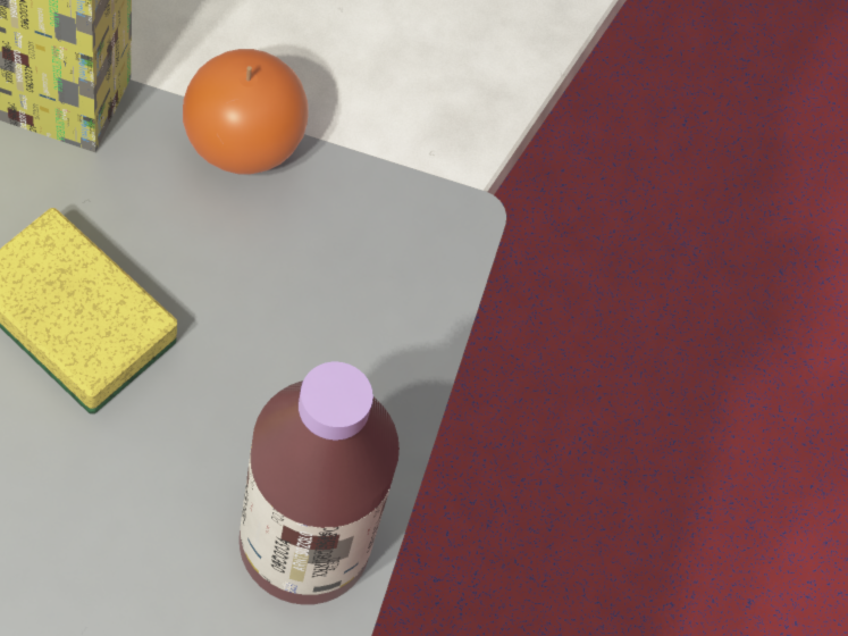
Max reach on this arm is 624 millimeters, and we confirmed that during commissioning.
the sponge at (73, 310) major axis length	98 millimeters
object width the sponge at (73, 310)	65 millimeters
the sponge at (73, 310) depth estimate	1012 millimeters
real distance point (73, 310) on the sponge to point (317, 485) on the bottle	208 millimeters
